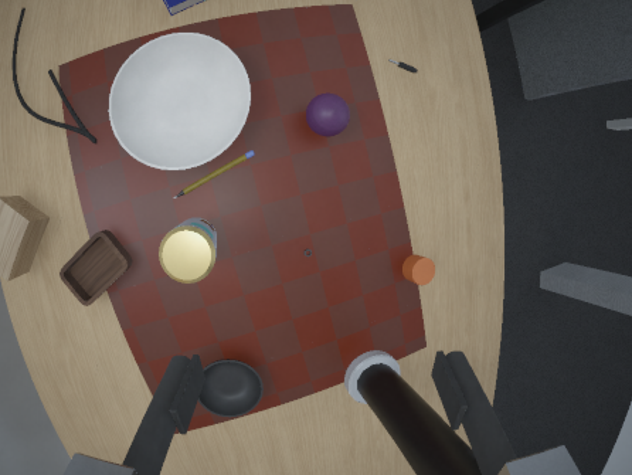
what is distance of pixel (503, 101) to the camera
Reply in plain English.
Pixel (503, 101) sits about 154 centimeters away.

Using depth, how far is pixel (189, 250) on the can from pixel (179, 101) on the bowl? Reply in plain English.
Roughly 21.6 centimeters.

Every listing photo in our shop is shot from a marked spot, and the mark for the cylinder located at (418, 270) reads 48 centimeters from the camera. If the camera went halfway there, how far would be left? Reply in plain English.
Going by the figure you gave, it's 24 centimeters.

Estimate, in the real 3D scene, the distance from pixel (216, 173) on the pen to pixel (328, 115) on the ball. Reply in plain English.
It comes to 15.5 centimeters.

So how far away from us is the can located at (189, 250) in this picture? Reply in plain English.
Depth: 29.1 centimeters.

